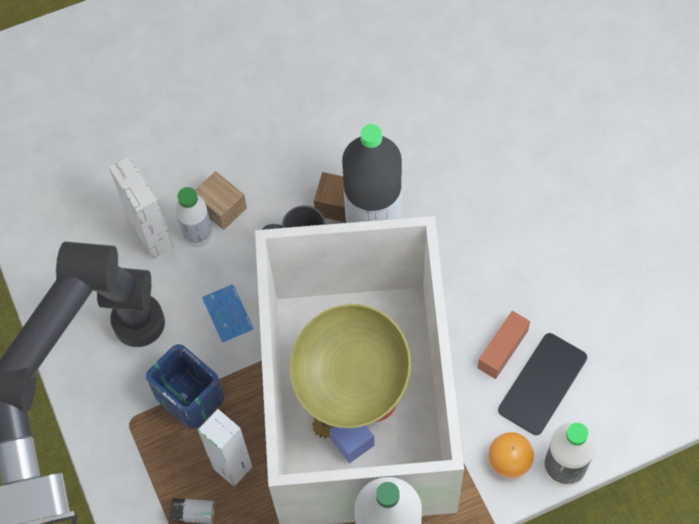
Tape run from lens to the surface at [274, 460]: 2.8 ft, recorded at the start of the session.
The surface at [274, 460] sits 2.8 ft from the camera.
